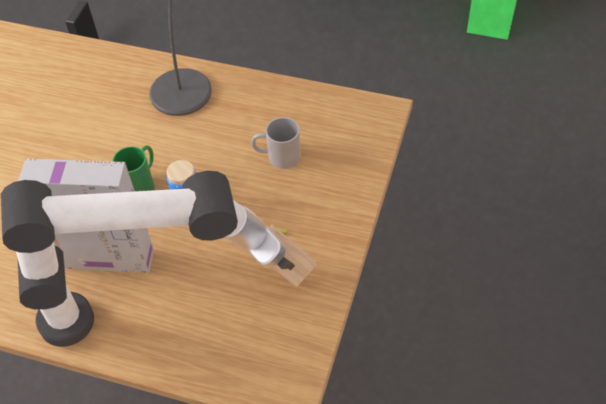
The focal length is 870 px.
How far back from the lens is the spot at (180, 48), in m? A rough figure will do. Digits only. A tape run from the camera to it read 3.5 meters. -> 3.5
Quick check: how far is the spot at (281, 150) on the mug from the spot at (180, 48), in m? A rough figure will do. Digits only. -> 1.7
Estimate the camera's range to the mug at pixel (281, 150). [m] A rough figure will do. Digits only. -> 2
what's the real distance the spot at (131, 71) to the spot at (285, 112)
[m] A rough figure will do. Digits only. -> 0.4
